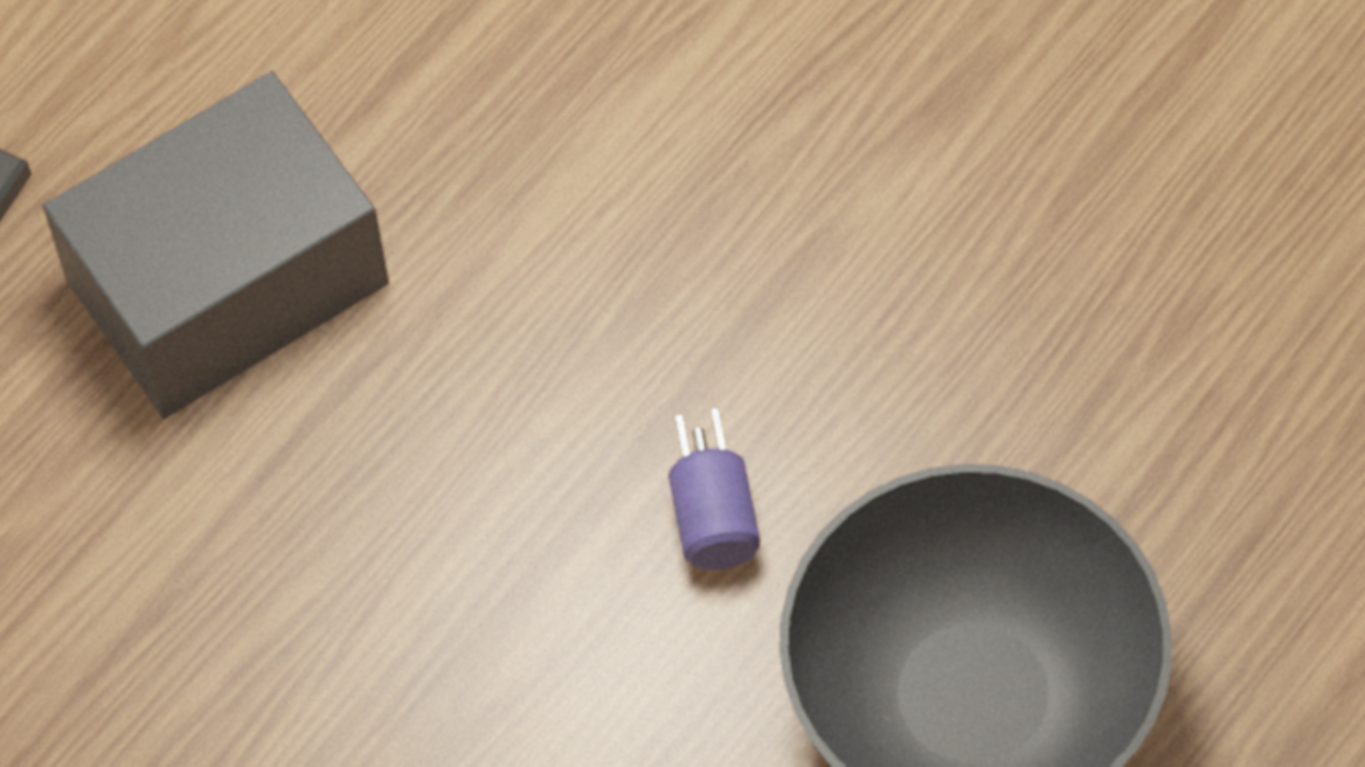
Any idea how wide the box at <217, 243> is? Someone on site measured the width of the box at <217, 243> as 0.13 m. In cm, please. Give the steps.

Actual size ≈ 13.0 cm (your figure)
Answer: 13.0 cm
